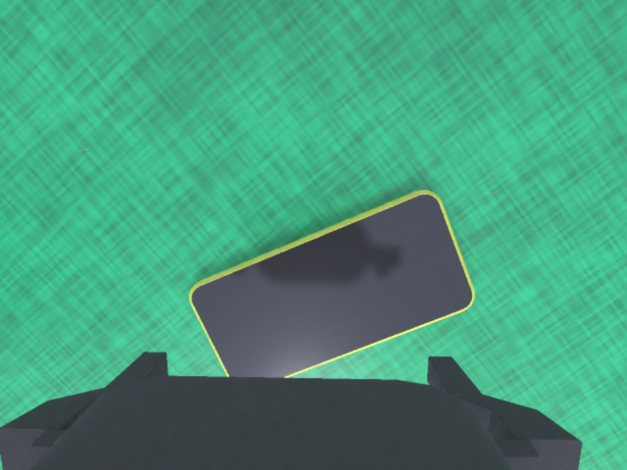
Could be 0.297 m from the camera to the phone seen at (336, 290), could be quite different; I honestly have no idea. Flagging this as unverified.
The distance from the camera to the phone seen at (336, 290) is 0.22 m.
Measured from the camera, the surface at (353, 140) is 0.212 m away.
